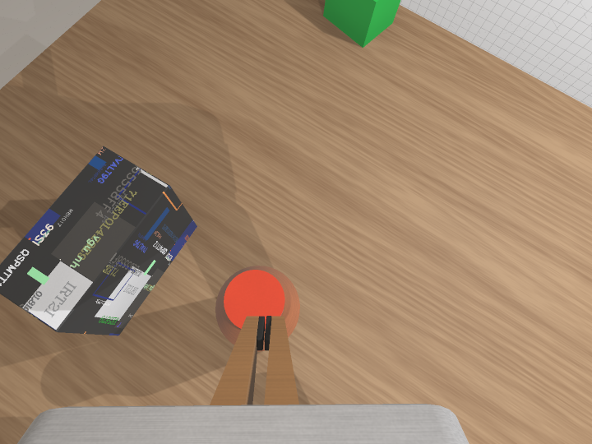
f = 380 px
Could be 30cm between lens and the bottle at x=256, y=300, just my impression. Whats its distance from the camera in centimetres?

19cm.

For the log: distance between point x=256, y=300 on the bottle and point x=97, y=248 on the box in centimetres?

11cm.

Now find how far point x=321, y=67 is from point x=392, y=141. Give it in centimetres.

11cm.

